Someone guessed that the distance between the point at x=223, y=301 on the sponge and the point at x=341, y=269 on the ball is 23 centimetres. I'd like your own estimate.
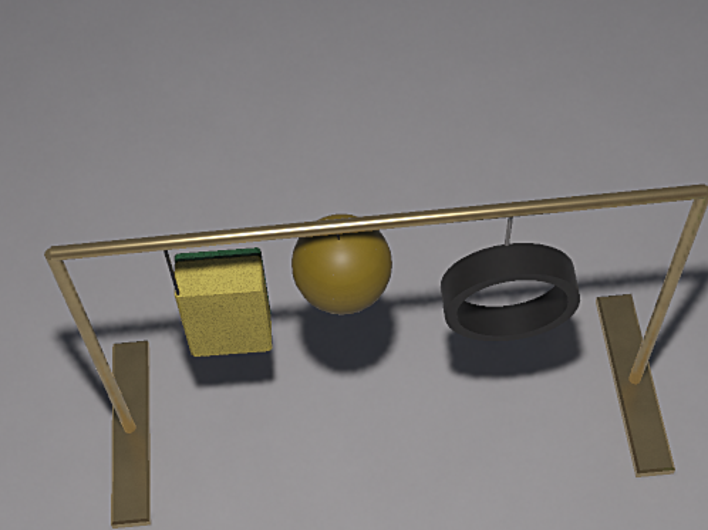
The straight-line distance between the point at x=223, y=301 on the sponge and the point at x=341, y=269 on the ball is 9.9 centimetres.
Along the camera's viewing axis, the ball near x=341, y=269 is 78.6 centimetres out.
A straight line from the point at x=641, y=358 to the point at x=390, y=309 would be 21.8 centimetres long.
